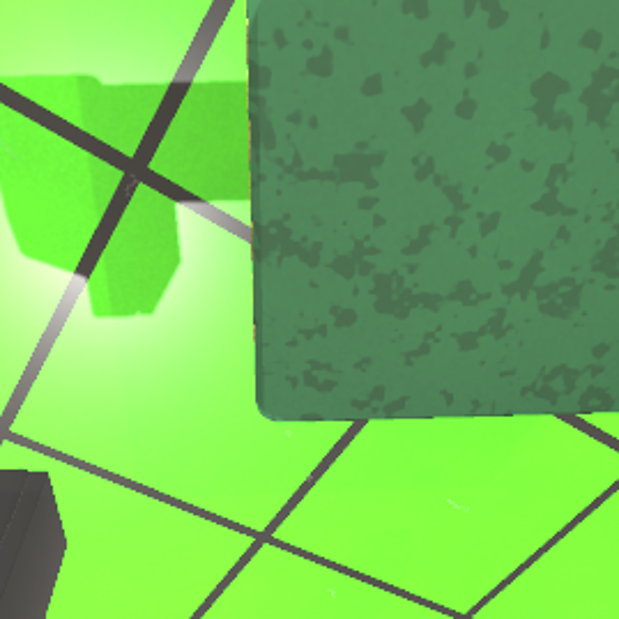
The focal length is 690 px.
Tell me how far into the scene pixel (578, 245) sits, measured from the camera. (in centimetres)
Close to 8.2 cm.
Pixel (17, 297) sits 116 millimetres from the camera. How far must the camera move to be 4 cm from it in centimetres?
Going by the figure you gave, it's 7.6 cm.
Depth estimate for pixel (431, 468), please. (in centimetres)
The camera is 14.1 cm from pixel (431, 468).
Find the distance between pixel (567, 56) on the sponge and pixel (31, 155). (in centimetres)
Straight line: 7.5 cm.
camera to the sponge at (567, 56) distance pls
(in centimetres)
7.2 cm from the camera.
